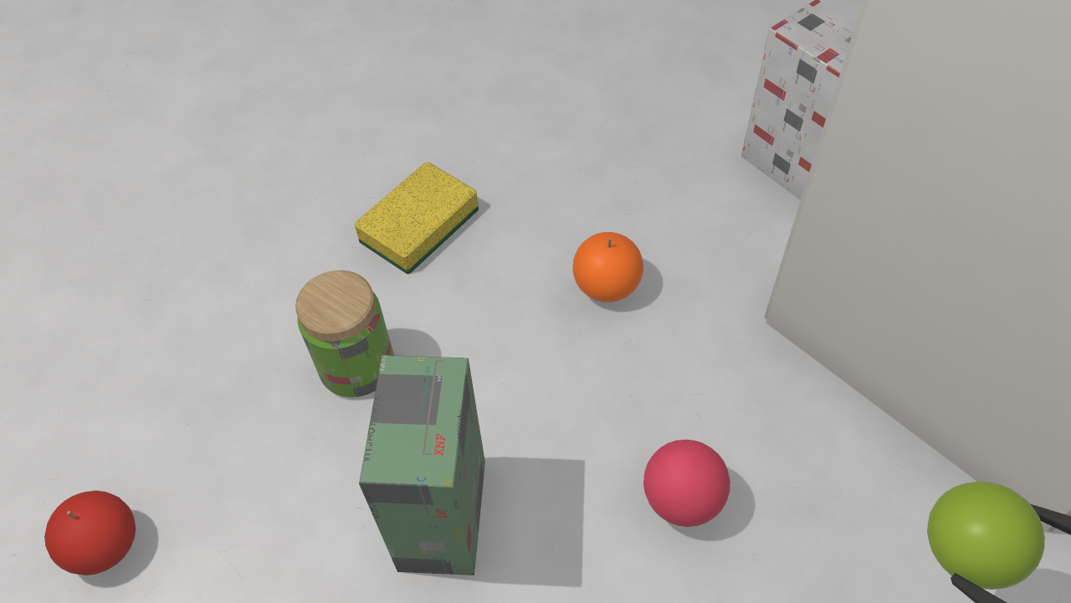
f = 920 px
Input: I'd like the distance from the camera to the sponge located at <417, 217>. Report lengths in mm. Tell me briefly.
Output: Looks like 885 millimetres.
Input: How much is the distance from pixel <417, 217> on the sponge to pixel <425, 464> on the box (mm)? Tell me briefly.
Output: I get 356 millimetres.
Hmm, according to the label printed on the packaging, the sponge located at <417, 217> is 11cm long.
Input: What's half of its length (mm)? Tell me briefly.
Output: It works out to 55 millimetres.
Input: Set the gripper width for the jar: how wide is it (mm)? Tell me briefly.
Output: 65 millimetres
